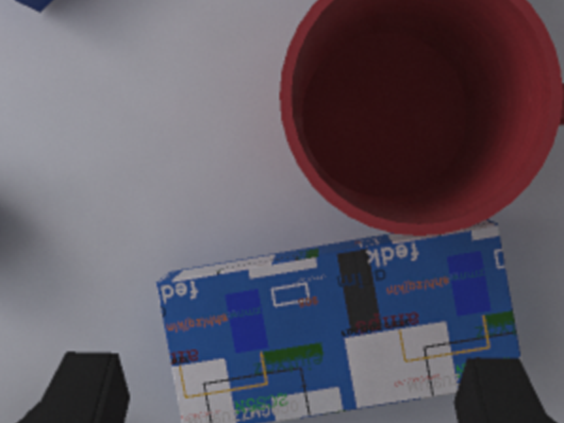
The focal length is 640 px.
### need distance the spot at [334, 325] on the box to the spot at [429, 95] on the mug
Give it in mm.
98 mm

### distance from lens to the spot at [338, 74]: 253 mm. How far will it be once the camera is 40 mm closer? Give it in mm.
213 mm

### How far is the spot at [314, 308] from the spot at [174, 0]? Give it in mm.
136 mm

